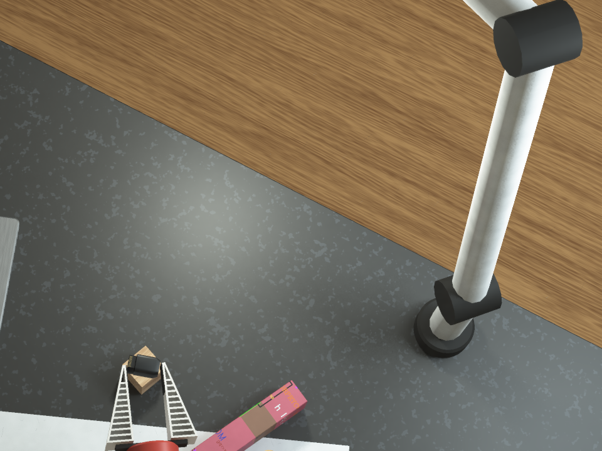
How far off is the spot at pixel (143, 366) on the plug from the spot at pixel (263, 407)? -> Around 0.26 meters
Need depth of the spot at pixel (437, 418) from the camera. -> Around 2.2 meters
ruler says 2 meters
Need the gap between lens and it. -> 2 meters
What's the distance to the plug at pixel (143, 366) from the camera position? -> Around 1.76 meters
